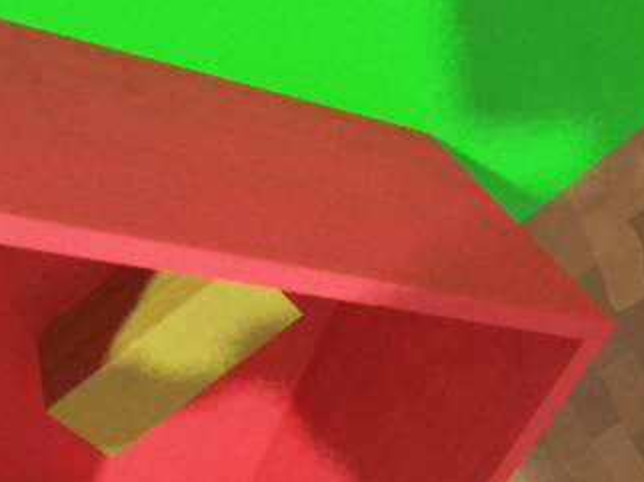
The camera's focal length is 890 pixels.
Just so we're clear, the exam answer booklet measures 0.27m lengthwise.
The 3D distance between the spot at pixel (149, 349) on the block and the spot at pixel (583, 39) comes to 0.128m.
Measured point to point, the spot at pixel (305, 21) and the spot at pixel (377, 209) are 0.055m apart.
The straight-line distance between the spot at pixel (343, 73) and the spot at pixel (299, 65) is 0.011m.
